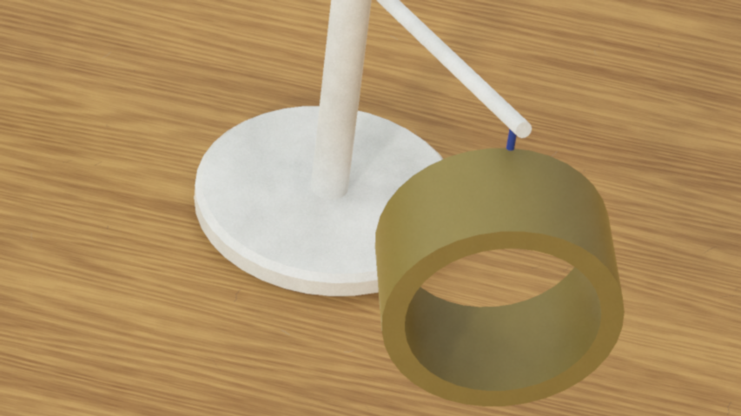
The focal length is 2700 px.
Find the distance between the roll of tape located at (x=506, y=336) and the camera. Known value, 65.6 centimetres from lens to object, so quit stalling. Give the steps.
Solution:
Depth = 65.6 cm (from the question)
No estimate is needed, so the answer is 65.6 cm.
